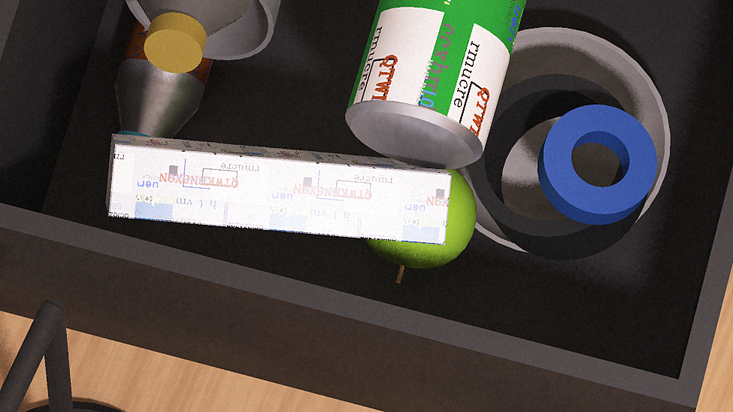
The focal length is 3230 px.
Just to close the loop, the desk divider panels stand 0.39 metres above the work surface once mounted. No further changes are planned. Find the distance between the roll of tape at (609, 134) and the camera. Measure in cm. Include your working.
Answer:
Physical size ≈ 6.2 cm
Endpoints: (548, 133), (645, 195)
Size in the image = sqrt((645 - 548)^2 + (195 - 133)^2) = 115 px
Depth = focal length * physical size / size in the image = 3230 * 6.2 / 115 = 174.1 cm
